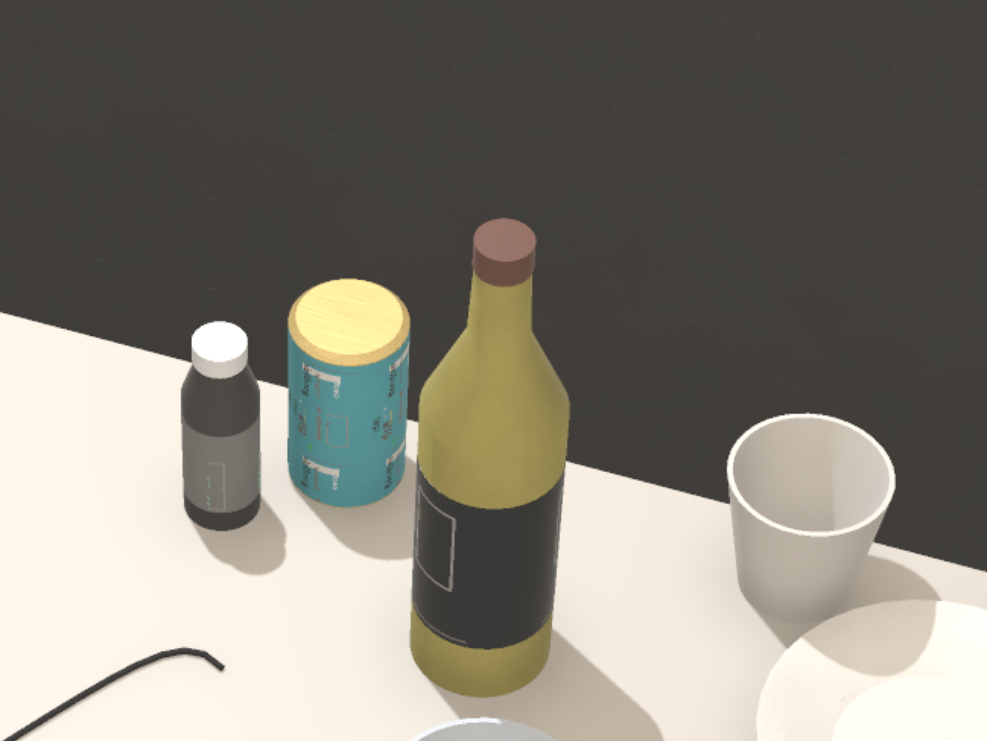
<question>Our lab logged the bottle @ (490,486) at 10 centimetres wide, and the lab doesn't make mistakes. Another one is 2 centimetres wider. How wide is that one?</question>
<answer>Going by the figure you gave, it's 12 centimetres.</answer>
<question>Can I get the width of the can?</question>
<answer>9 centimetres</answer>
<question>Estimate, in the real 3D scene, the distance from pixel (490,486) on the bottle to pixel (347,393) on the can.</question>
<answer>22 centimetres</answer>
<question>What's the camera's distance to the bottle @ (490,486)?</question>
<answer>The camera is 251 centimetres from the bottle @ (490,486).</answer>
